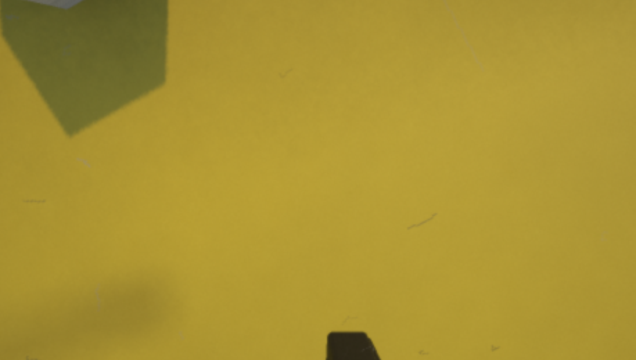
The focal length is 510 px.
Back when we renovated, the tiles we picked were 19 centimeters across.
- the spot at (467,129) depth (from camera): 17.4 centimeters.
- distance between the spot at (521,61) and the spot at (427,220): 5.9 centimeters.
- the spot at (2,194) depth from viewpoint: 15.8 centimeters.
